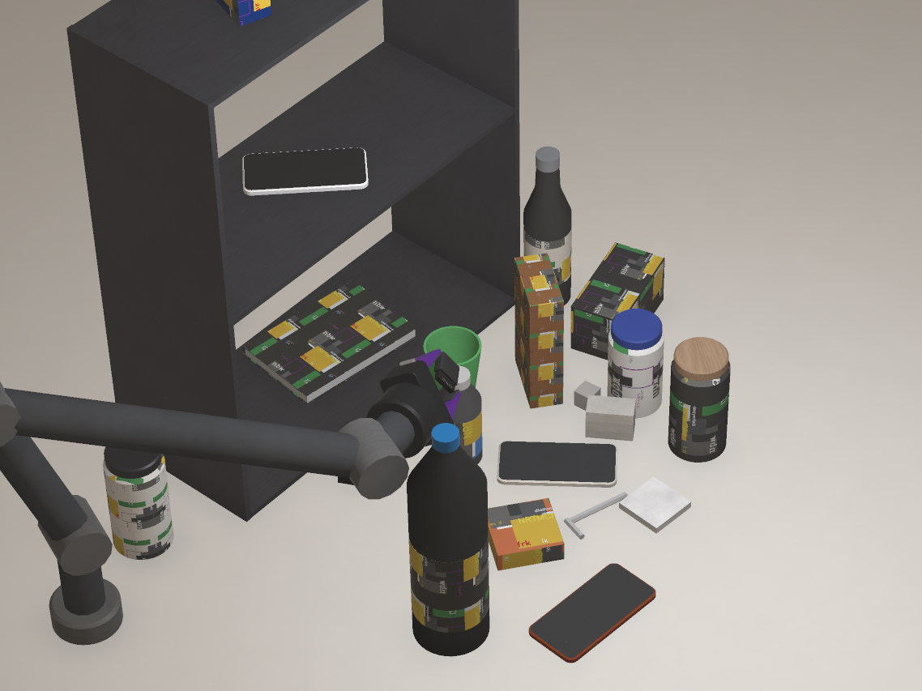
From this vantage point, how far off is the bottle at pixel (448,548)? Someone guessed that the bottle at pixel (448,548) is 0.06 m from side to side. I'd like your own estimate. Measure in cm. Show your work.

Real span ≈ 8.6 cm
Endpoints: (409, 540), (488, 538)
Apparent span = sqrt((488 - 409)^2 + (540 - 538)^2) = 79 px
Focal length ≈ 3070 px
Distance from the camera = focal length * real span / apparent span = 3070 * 8.6 / 79 = 334.2 cm
